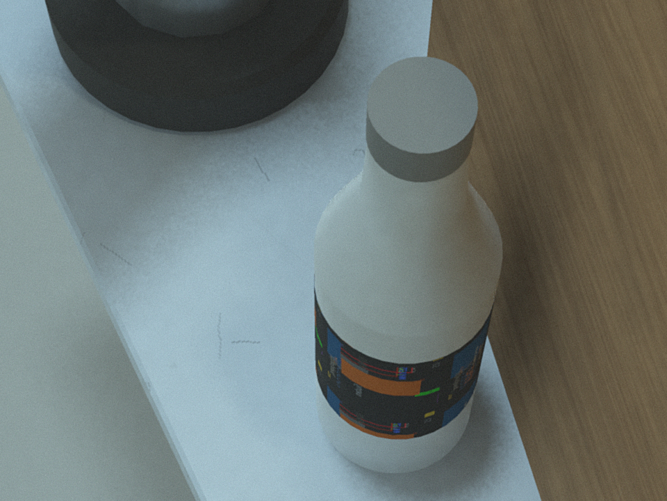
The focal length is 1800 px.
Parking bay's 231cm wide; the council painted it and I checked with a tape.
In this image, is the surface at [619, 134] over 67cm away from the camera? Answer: No.
